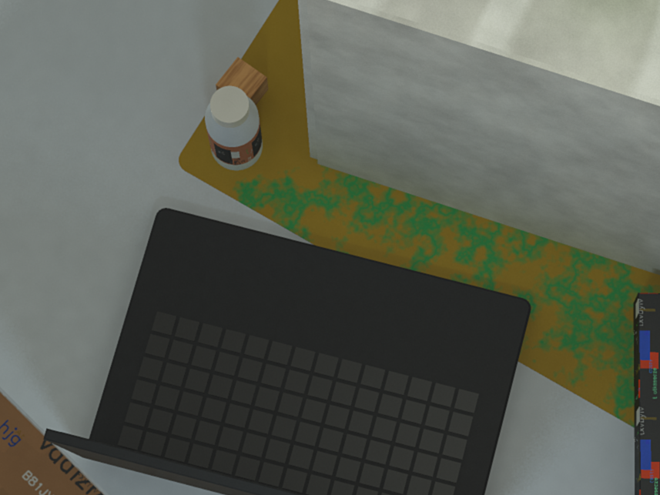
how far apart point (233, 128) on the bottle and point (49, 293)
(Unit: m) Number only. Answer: 0.21
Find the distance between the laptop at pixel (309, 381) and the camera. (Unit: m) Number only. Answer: 1.84
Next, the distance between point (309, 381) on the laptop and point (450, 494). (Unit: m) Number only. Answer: 0.14
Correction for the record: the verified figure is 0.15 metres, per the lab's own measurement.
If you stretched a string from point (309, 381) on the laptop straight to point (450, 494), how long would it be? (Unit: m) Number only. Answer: 0.15
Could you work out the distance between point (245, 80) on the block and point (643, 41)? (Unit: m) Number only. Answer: 0.48
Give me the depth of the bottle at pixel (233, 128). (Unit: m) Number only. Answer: 1.91
